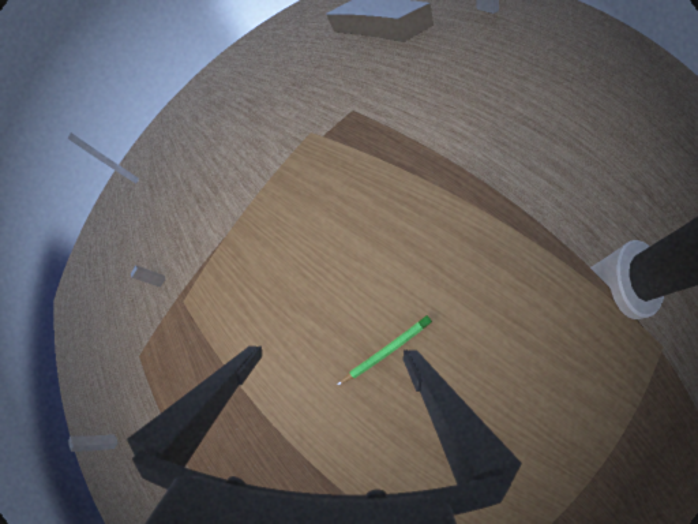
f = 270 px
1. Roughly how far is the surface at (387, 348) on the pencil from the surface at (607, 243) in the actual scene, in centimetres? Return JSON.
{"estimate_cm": 119.9}
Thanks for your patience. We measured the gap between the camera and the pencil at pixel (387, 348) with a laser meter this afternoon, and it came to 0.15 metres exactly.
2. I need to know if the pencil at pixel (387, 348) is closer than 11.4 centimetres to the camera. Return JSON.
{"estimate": false}
